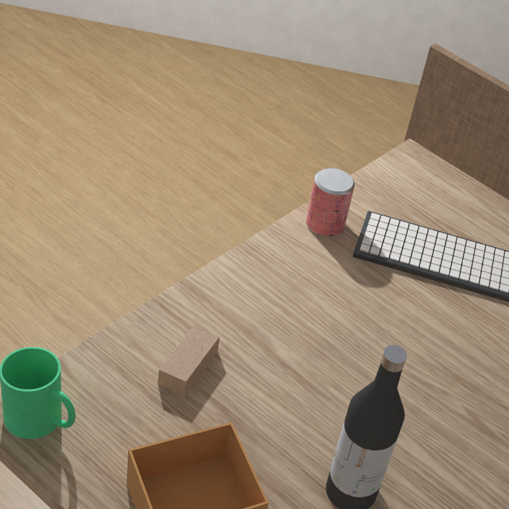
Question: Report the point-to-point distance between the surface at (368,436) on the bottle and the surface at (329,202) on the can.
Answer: 59cm

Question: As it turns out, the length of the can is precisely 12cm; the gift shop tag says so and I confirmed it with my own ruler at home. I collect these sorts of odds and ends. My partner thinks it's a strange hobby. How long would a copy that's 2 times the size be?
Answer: 24cm

